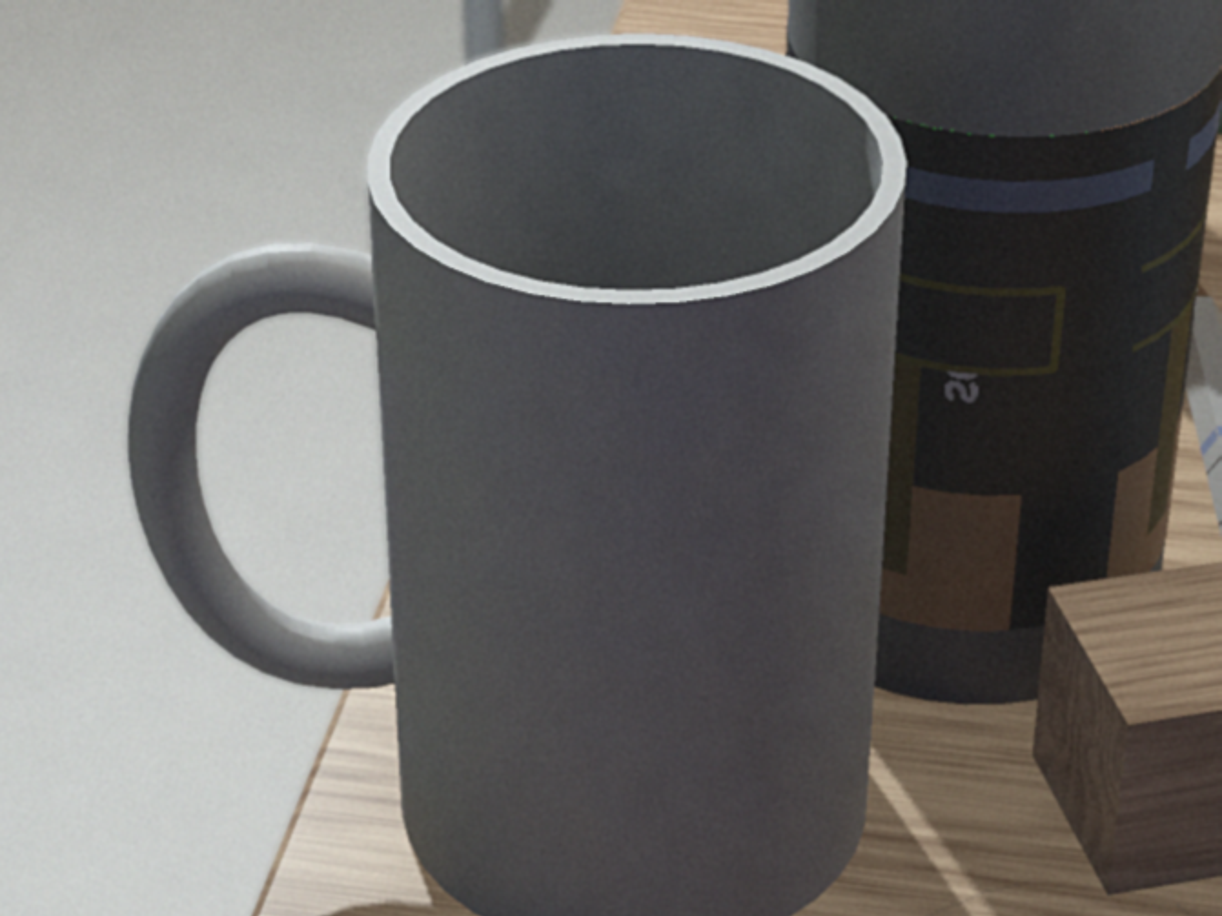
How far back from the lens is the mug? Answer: 412 millimeters
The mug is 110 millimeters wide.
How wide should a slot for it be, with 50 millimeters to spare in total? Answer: 160 millimeters
